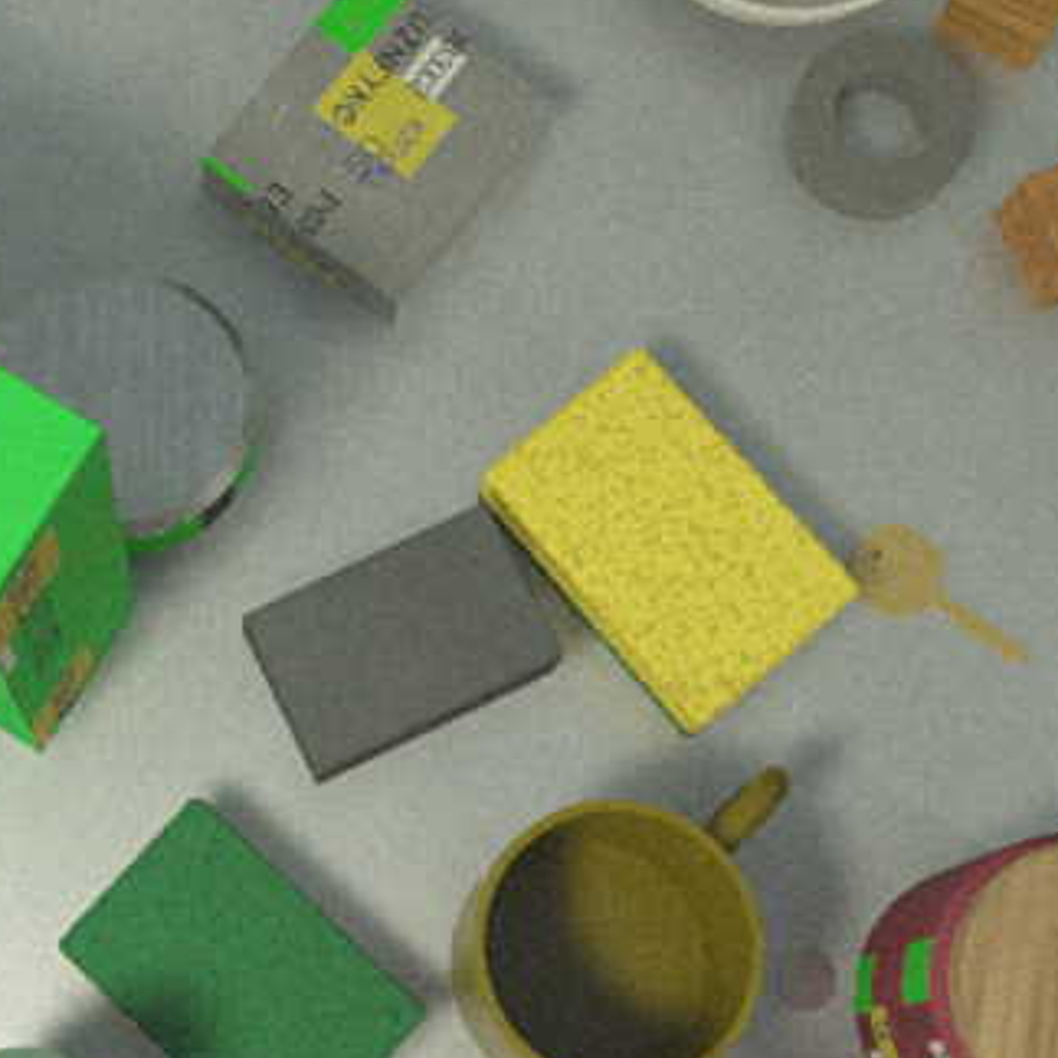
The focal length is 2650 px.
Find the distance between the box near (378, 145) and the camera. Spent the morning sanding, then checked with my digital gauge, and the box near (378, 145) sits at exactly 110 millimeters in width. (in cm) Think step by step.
Actual size = 11.0 cm (from the question)
Endpoints: (278, 66), (476, 222)
Size in the image = sqrt((476 - 278)^2 + (222 - 66)^2) = 252 px
Depth = focal length * actual size / size in the image = 2650 * 11.0 / 252 = 115.7 cm
